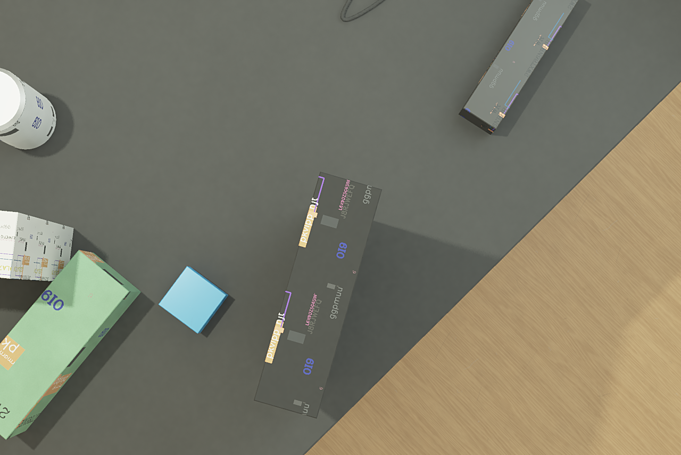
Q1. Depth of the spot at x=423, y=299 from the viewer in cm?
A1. 109

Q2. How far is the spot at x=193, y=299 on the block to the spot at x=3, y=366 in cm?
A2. 21

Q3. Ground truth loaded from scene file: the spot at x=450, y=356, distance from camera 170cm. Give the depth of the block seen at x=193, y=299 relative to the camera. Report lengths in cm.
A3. 104

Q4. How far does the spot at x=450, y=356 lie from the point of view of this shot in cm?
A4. 170

